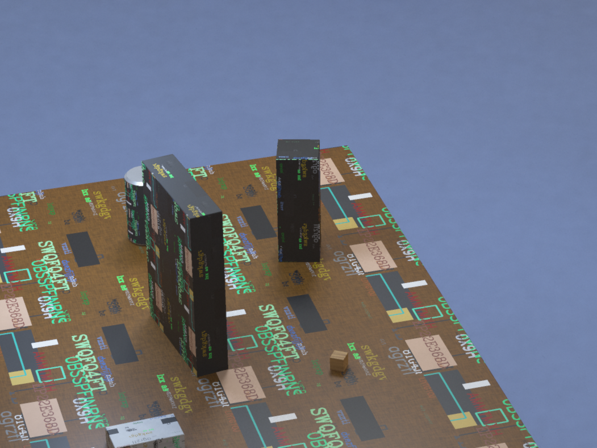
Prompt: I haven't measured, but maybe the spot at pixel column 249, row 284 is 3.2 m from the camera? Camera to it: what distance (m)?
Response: 3.8 m

